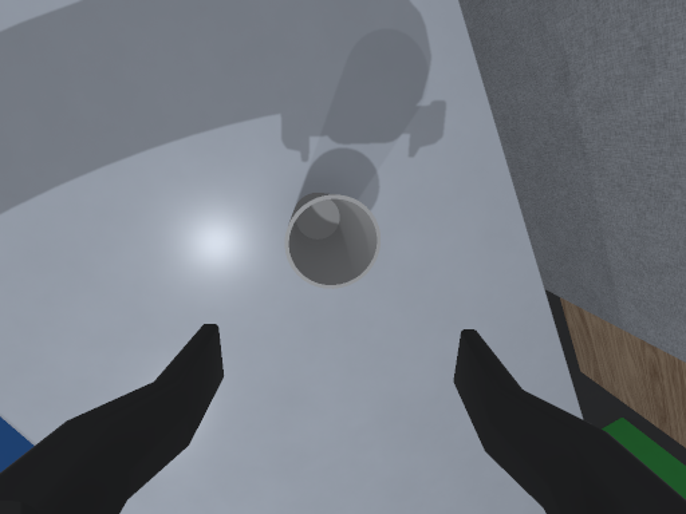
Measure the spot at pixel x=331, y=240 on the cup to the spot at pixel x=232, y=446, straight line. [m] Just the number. 0.283
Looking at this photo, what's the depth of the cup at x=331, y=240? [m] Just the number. 0.346
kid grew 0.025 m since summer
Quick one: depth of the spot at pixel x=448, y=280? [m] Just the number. 0.405
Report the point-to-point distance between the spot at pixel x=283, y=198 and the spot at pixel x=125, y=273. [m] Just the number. 0.169
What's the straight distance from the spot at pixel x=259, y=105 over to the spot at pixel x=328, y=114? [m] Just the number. 0.064
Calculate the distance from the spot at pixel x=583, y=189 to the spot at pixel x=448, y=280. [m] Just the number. 0.505
